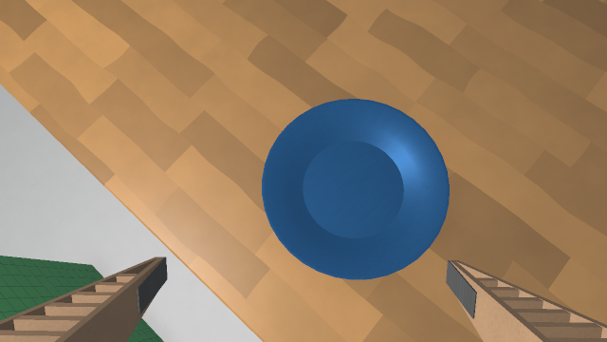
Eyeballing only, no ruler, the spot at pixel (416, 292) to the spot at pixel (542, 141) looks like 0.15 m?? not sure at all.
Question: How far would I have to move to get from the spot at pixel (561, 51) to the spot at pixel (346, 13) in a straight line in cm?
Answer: 22.5 centimetres

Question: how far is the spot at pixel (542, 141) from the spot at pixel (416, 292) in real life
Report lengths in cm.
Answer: 19 centimetres

